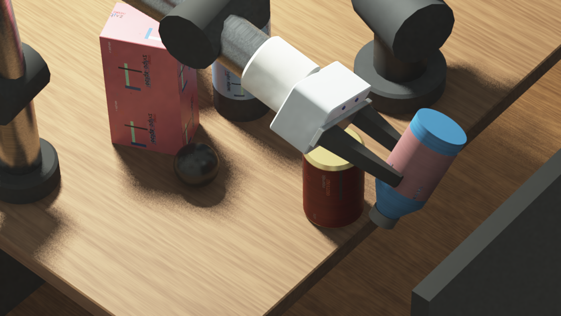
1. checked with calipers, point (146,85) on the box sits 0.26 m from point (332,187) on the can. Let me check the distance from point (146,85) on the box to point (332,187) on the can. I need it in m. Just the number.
0.26
